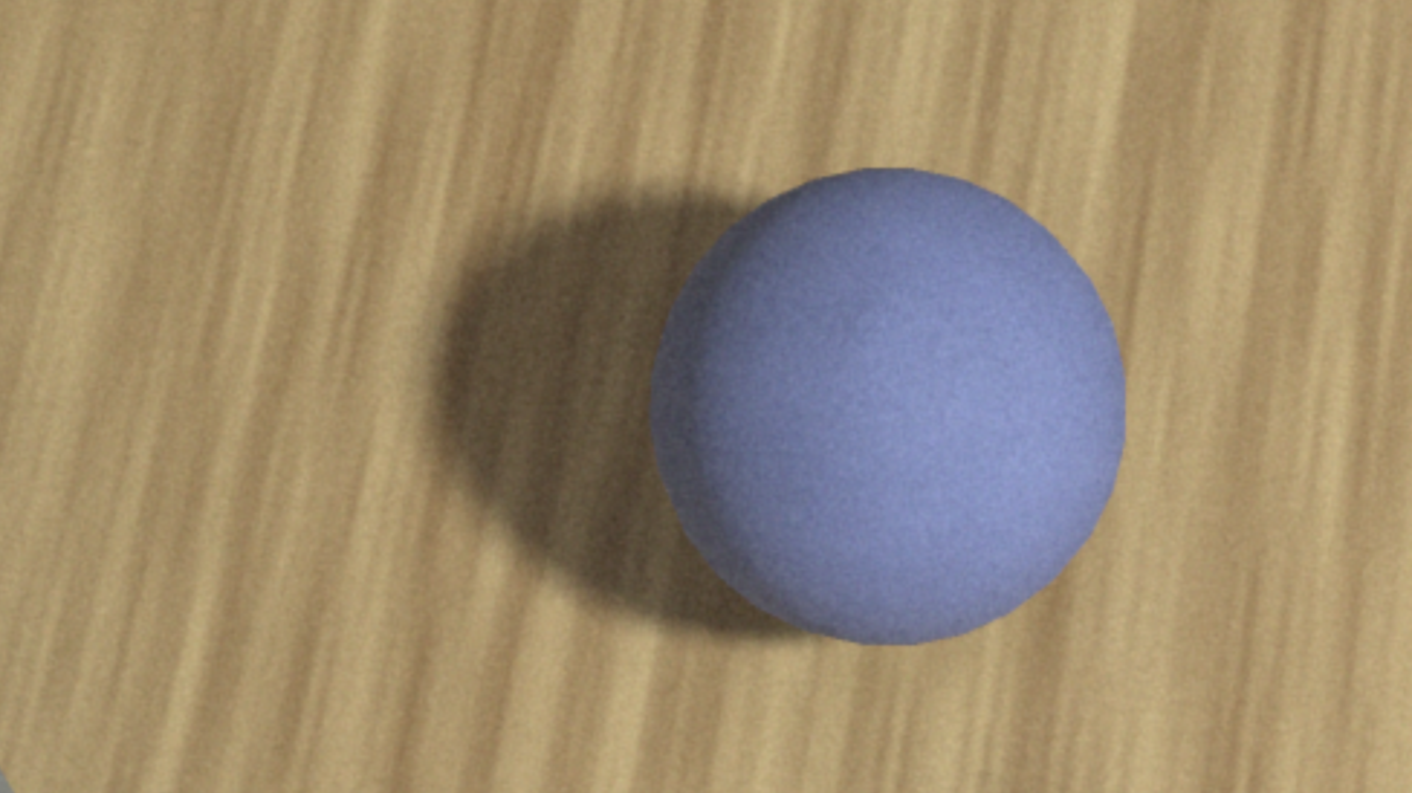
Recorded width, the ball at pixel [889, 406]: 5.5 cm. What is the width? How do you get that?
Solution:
Actual span ≈ 5.5 cm (your figure)
There's nothing to calculate: the width is 5.5 cm.
